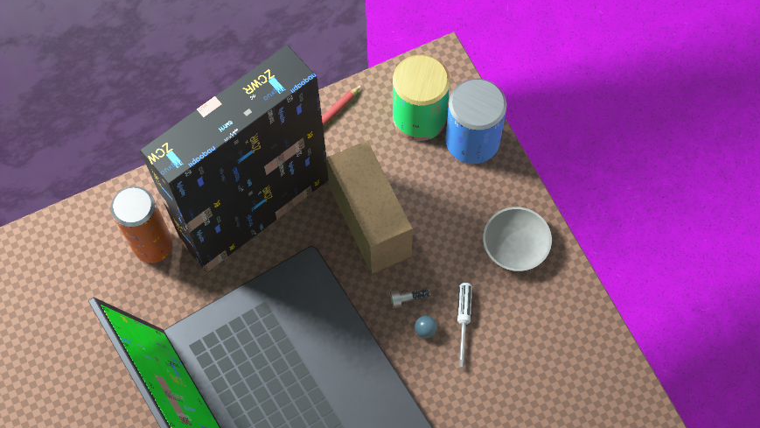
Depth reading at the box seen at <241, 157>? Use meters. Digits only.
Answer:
1.36
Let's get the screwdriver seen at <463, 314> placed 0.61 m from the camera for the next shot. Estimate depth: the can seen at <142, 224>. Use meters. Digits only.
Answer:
1.43
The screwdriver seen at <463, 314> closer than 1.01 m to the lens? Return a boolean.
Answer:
False
